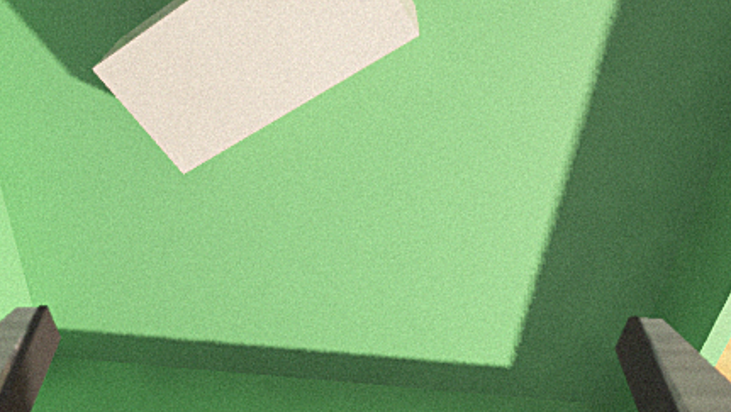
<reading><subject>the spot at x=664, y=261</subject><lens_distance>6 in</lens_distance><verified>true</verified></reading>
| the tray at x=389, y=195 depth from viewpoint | 6 in |
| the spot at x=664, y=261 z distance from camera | 6 in |
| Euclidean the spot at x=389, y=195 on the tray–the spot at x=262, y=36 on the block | 2 in |
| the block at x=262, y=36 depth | 4 in |
